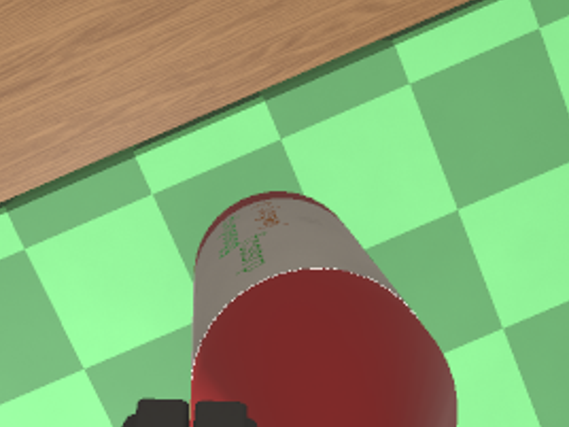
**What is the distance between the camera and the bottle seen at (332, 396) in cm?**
16.6 cm.

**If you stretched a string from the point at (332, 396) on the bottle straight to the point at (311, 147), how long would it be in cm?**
Somewhere around 15.6 cm.

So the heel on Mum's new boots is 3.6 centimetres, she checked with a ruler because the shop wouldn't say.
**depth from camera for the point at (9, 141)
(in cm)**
Depth: 120.6 cm.

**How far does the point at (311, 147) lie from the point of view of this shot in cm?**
Around 31 cm.

